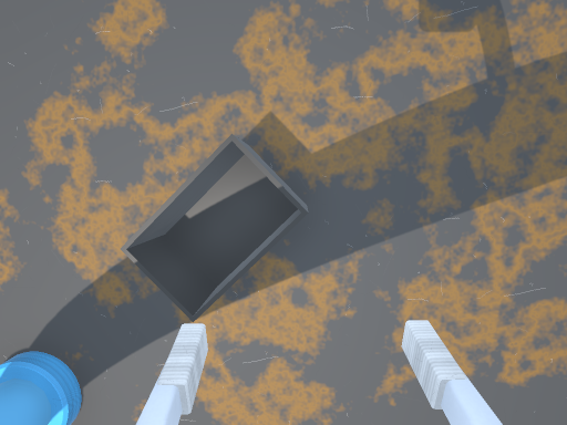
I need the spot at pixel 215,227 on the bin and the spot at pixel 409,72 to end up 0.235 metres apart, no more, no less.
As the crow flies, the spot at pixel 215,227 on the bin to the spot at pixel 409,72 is 0.214 metres.
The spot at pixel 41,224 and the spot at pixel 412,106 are 0.355 metres apart.
